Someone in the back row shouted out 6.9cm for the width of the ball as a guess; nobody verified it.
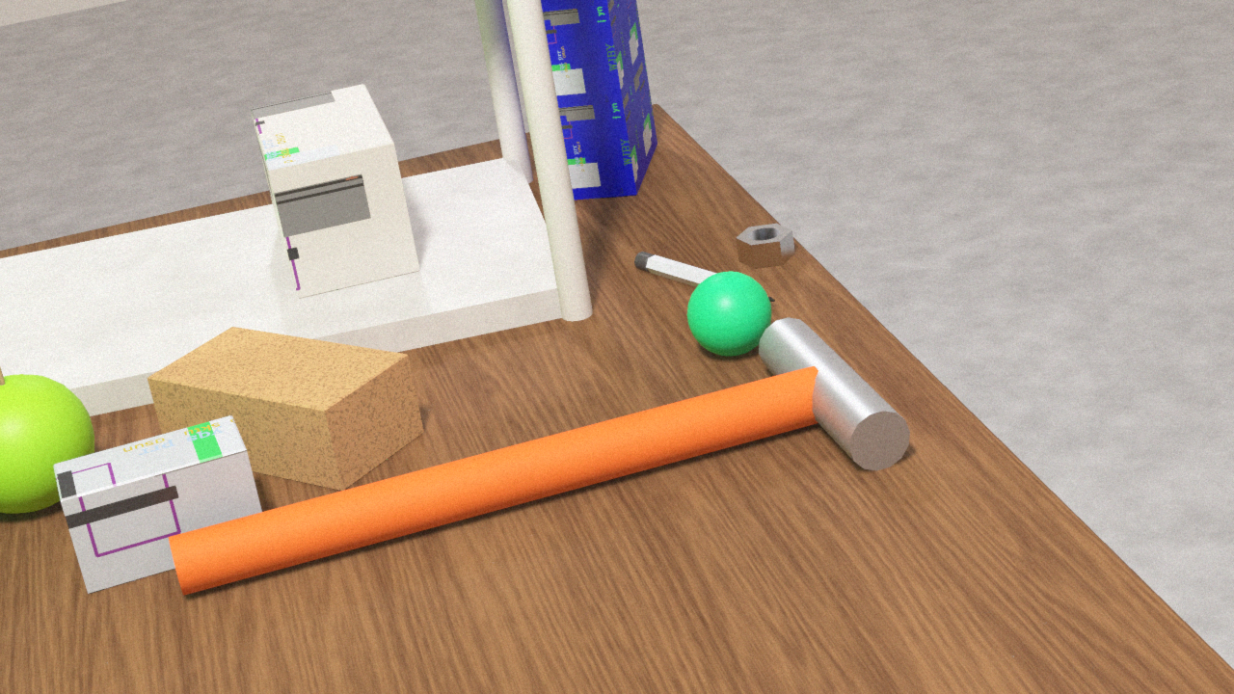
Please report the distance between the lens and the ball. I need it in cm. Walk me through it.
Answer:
Real size ≈ 3.9 cm
Edges: (687, 313), (771, 313)
Size in pixels = 771 - 687 = 84 px
Focal length ≈ 2060 px
Distance from the camera = focal length · real size / size in pixels = 2060 · 3.9 / 84 = 95.6 cm
